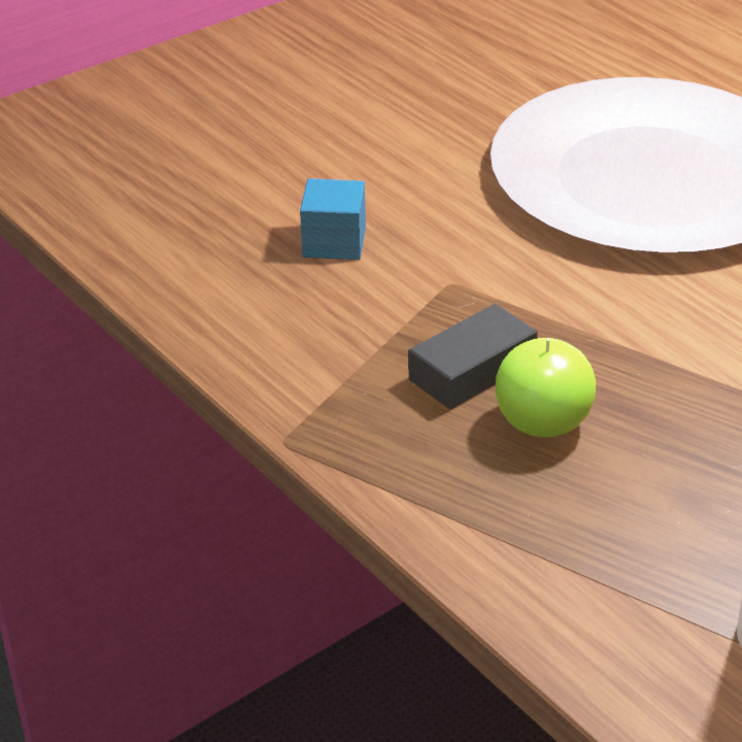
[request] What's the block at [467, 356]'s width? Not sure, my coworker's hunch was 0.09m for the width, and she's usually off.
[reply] 0.05m
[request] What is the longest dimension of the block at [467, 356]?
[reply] 0.09m
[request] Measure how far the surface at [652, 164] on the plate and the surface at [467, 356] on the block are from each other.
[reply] 0.33m
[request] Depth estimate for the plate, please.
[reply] 1.47m
